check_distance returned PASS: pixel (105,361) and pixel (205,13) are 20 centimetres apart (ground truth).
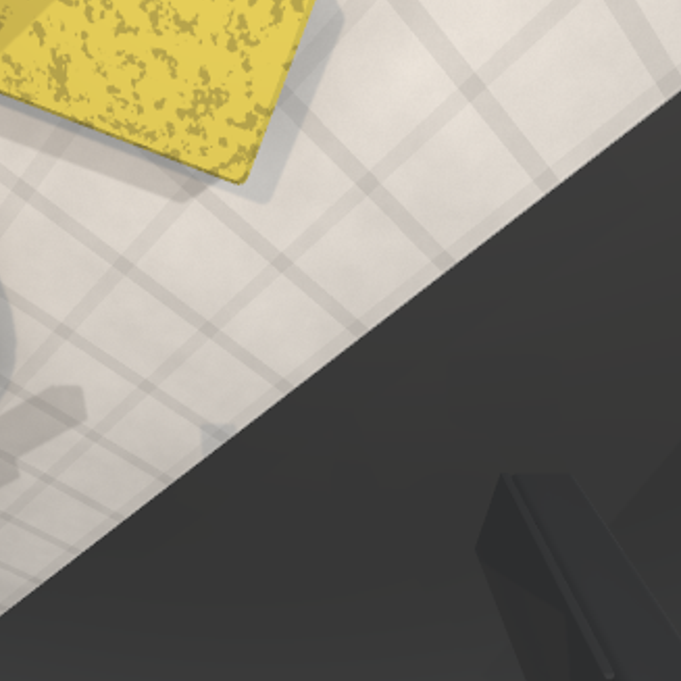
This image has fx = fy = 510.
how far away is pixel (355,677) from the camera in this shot 242.1 centimetres.
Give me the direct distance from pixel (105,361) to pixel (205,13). 20 centimetres.
